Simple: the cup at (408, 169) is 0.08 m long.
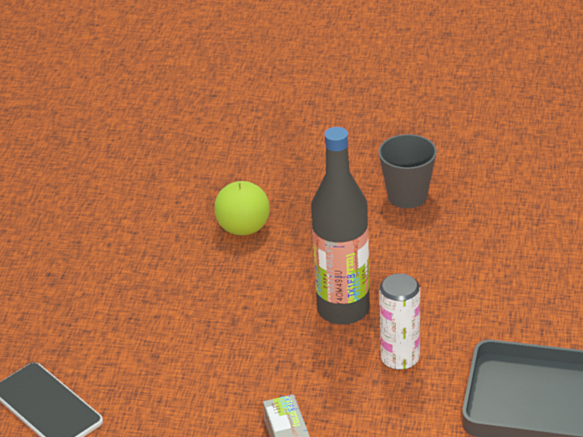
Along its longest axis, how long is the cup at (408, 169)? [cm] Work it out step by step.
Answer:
Actual span ≈ 8.0 cm (your figure)
There's nothing to calculate: the length is 8.0 cm.
